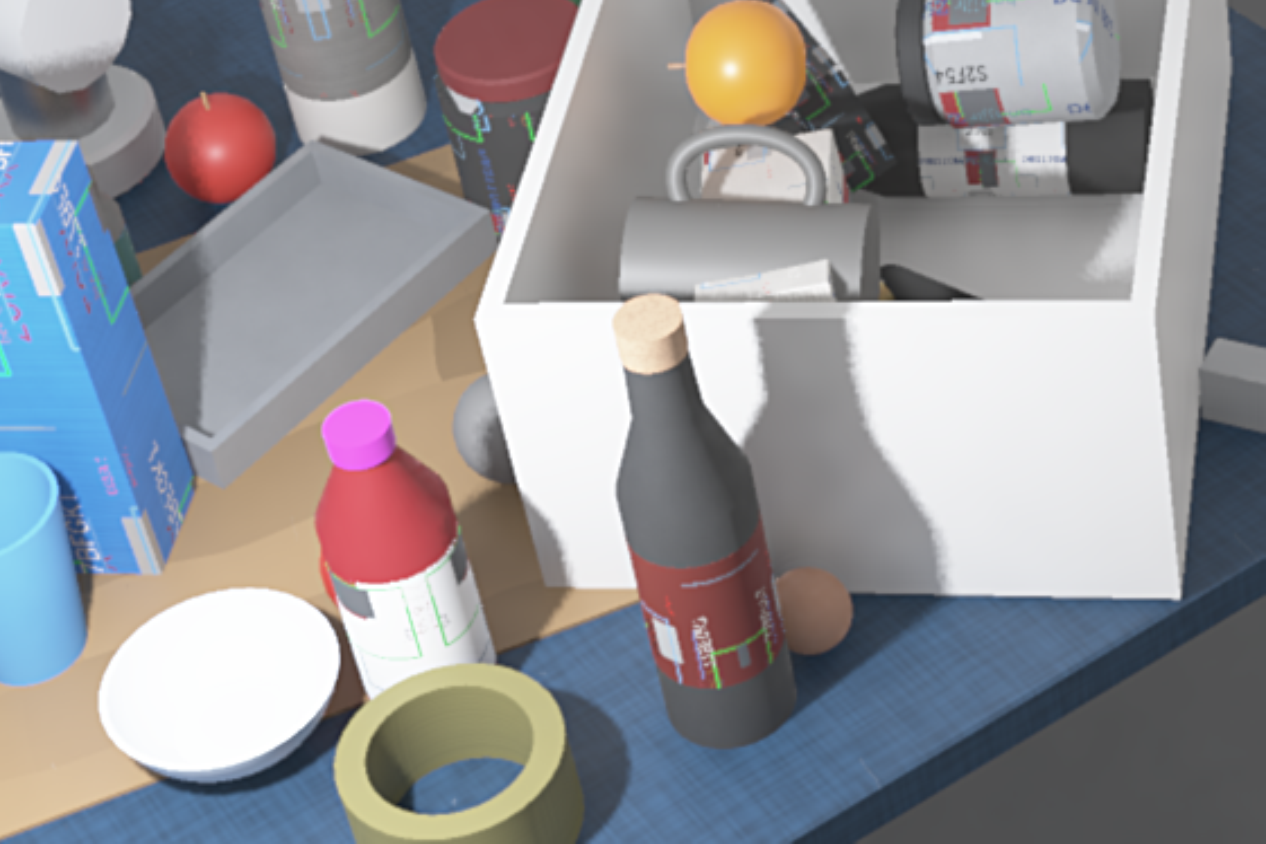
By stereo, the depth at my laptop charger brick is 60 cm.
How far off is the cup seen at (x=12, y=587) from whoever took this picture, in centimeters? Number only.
157
